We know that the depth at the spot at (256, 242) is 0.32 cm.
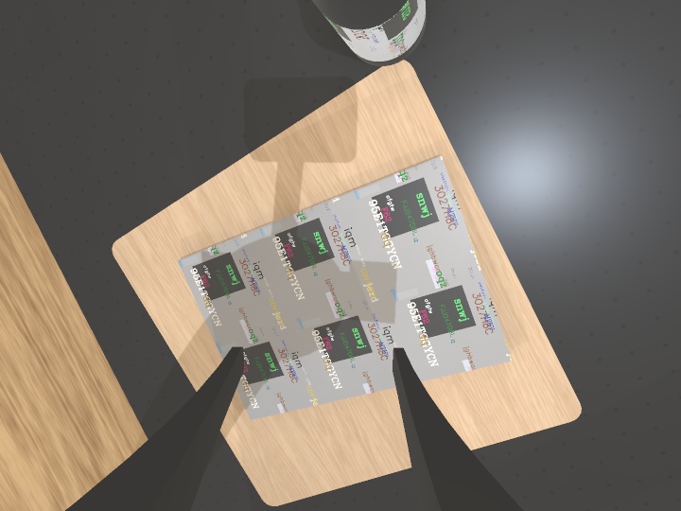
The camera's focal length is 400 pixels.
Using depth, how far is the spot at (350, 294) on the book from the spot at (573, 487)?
0.236 m.

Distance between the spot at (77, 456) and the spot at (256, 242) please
0.522 m.

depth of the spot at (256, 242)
I think there's been a mix-up: it looks like 0.321 m, not 0.32 cm.

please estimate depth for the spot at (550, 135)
0.263 m.

